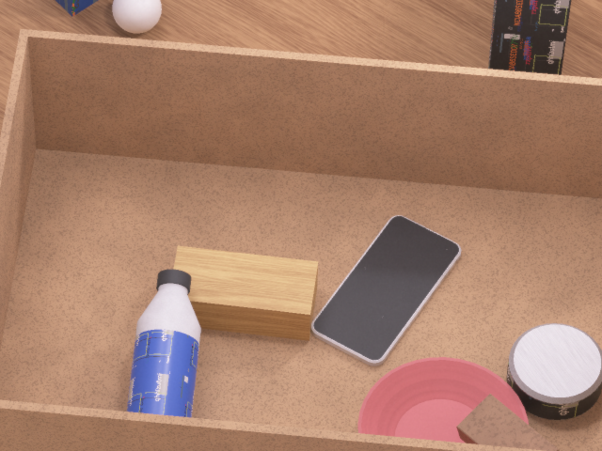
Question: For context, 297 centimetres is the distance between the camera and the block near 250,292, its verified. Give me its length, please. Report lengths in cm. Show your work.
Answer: Distance ≈ 297.0 cm (as stated)
Opposite edges: (191, 287), (314, 301)
Apparent span = √((314 - 191)² + (301 - 287)²) = 124 px
Focal length ≈ 3340 px
Actual span = distance × apparent span / focal length = 297.0 × 124 / 3340 = 11.0 cm
